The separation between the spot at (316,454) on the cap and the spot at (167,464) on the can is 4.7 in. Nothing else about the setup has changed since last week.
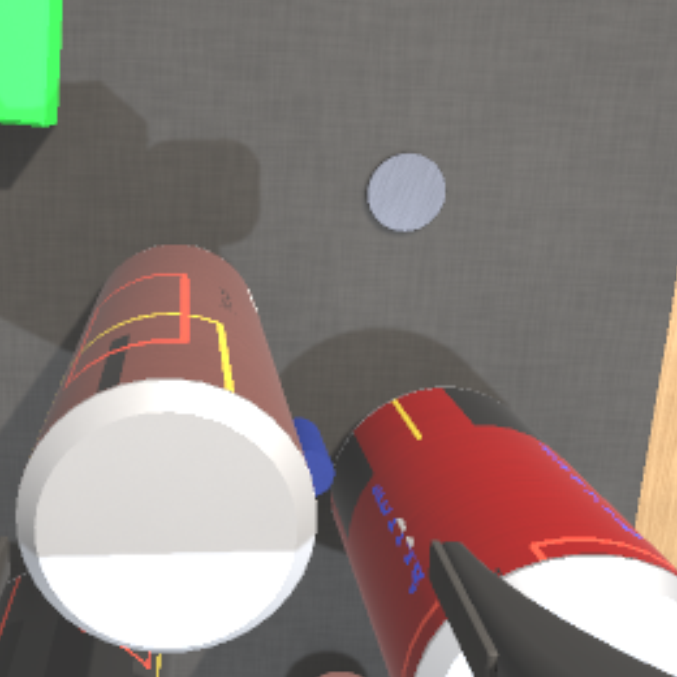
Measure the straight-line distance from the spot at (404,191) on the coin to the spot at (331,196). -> roughly 0.9 in
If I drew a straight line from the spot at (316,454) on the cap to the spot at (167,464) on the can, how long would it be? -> 4.7 in
